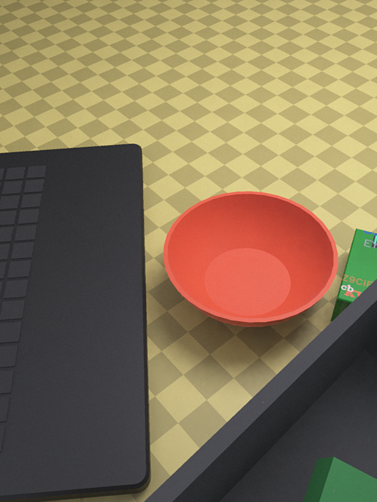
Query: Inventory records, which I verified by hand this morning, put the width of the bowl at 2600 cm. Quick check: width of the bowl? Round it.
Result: That 2600 cm doesn't fit this picture. I'd estimate 12 cm.
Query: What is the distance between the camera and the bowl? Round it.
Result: 42 cm
